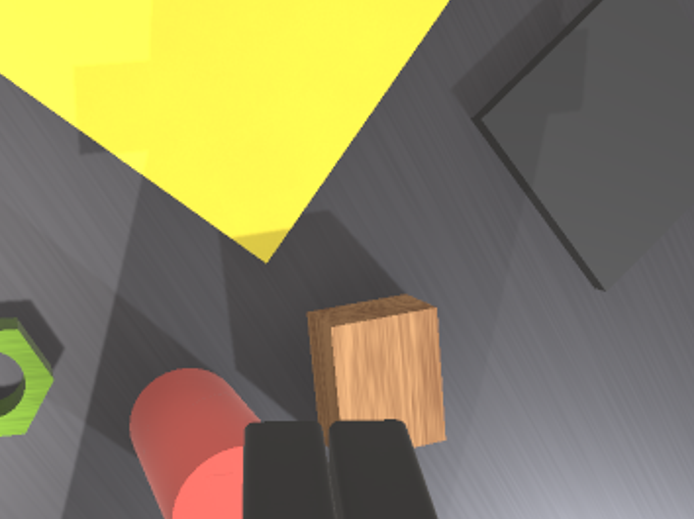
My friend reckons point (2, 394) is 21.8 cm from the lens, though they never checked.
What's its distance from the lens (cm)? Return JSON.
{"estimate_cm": 22.1}

